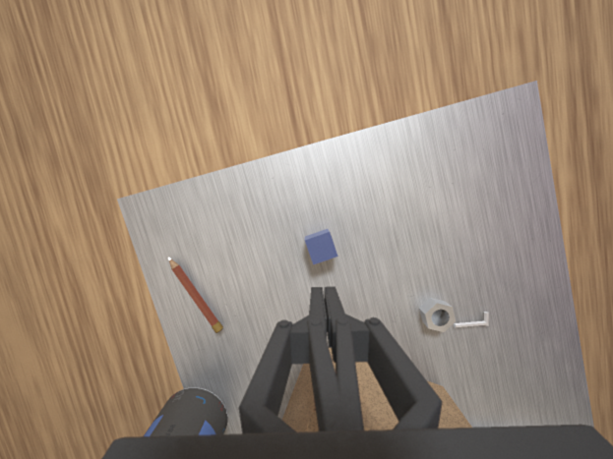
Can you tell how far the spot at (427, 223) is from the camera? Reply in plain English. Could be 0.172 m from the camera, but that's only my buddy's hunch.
0.25 m from the camera.
